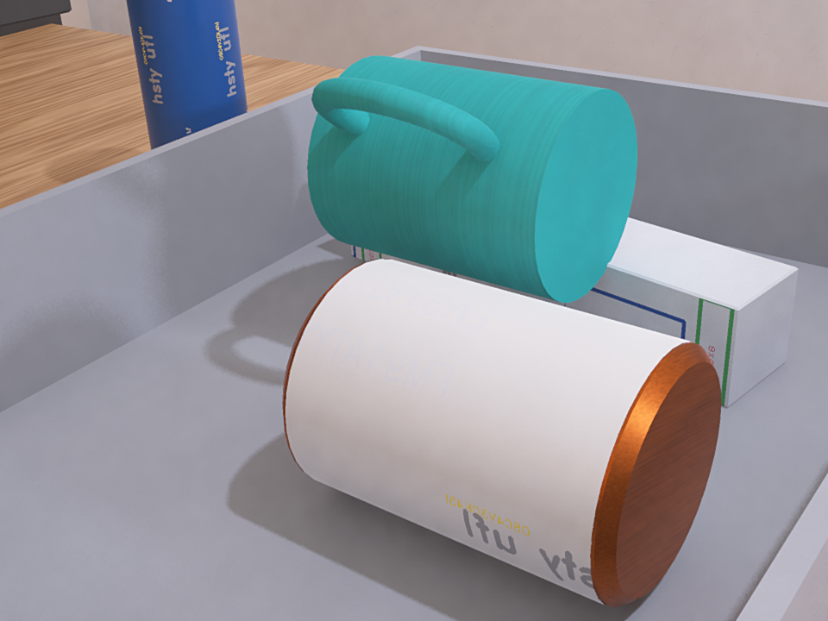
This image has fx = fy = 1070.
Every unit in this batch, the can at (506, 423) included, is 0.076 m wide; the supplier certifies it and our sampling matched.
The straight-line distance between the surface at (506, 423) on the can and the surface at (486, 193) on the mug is 0.111 m.
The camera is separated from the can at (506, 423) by 0.295 m.
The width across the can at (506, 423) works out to 0.076 m.
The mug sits 0.379 m from the camera.
